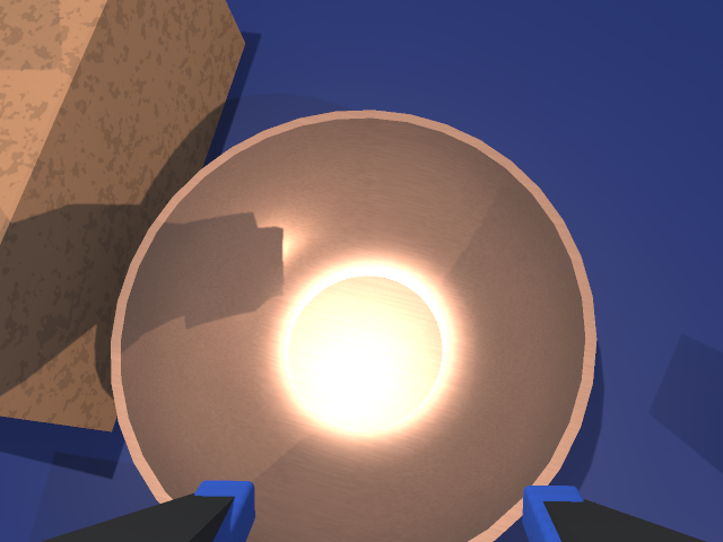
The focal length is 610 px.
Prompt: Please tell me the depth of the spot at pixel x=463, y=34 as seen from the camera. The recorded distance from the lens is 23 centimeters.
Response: 23 centimeters

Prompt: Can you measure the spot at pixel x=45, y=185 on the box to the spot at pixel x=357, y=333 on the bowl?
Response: about 9.6 centimeters

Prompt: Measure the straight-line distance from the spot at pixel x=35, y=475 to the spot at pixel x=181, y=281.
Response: about 8 centimeters

